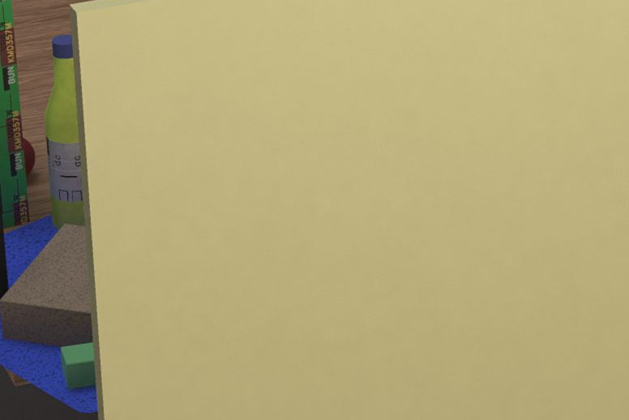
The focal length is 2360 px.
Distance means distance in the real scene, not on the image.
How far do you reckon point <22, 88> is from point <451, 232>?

approximately 1.1 meters

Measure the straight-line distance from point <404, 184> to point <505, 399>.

approximately 0.27 meters

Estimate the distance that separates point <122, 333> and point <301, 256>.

approximately 0.18 meters

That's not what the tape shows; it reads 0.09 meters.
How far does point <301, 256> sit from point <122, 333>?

0.09 meters

